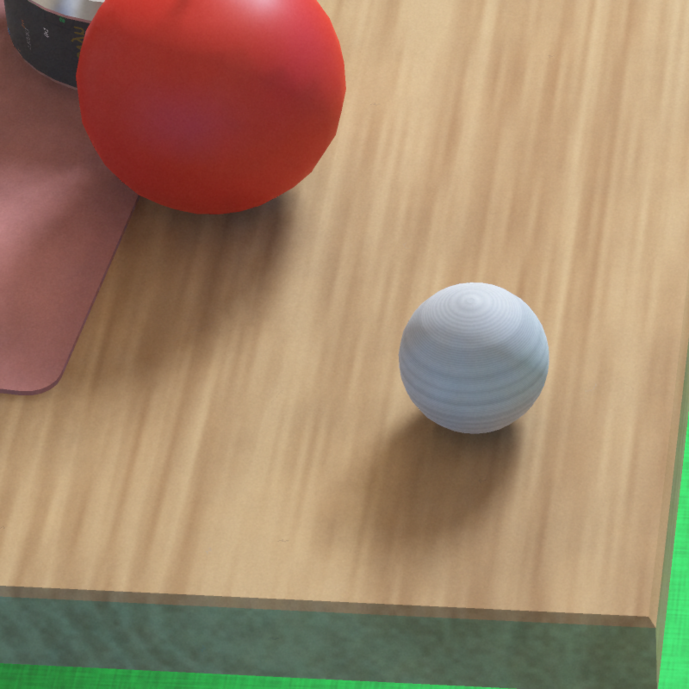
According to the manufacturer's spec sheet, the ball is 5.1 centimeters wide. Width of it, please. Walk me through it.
Real size ≈ 5.1 cm (as stated)
No estimate is needed, so the answer is 5.1 cm.
